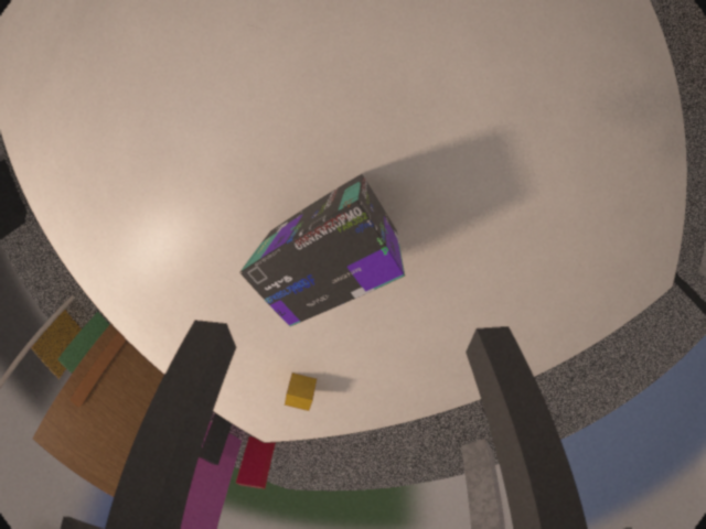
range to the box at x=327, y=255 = 6.3 inches
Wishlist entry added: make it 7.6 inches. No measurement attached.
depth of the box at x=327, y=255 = 6.3 inches
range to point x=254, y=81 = 6.4 inches
